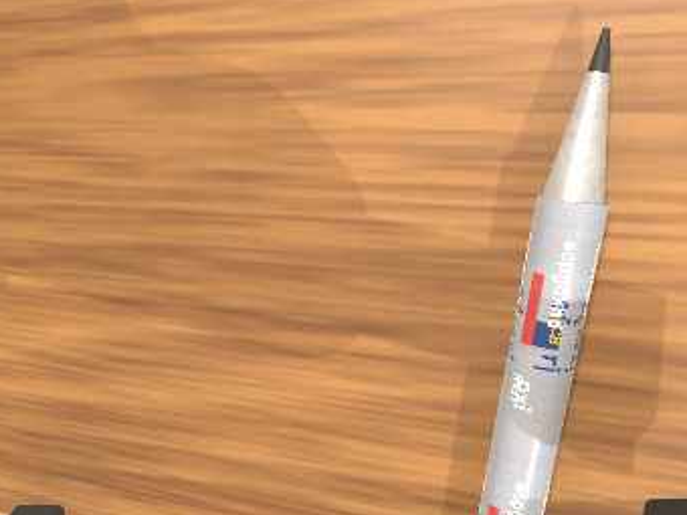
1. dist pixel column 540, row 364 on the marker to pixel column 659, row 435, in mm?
31 mm
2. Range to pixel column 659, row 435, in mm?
156 mm
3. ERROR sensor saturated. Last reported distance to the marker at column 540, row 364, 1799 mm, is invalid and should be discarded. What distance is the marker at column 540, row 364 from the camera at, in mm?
149 mm
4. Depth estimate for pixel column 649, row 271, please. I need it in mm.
152 mm
